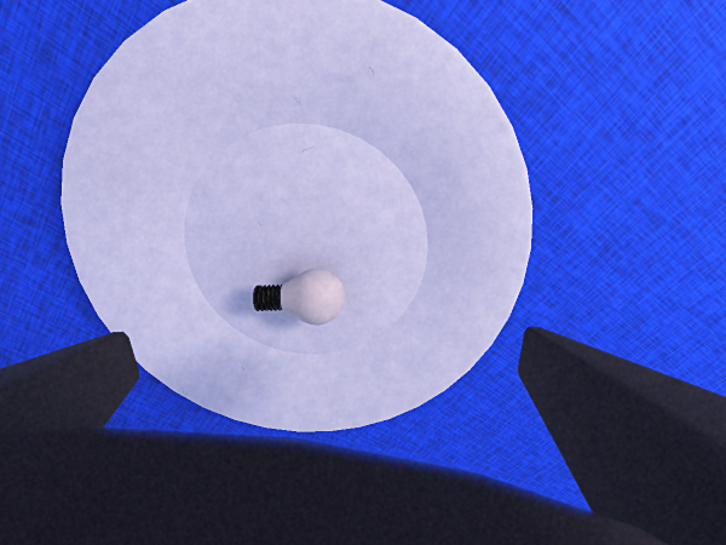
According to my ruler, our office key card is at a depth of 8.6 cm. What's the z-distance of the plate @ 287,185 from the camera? 16.7 cm
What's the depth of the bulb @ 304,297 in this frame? 16.1 cm
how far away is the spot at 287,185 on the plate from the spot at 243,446 16.6 cm
